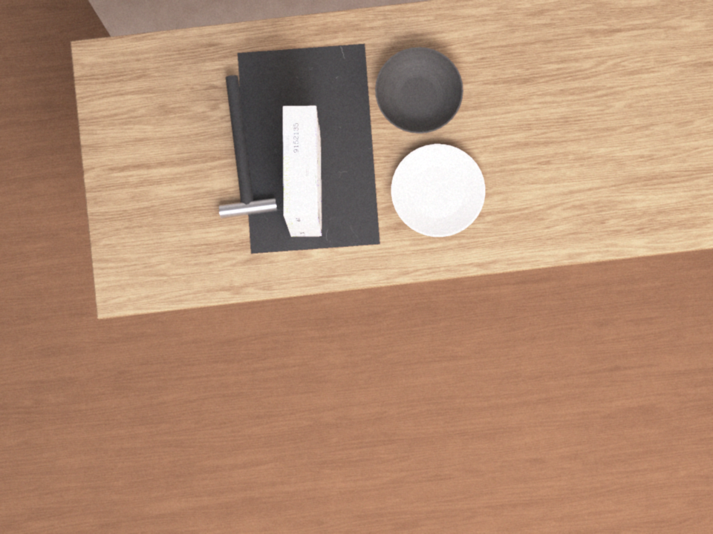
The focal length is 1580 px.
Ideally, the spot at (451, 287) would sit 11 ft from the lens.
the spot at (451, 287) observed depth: 12.8 ft
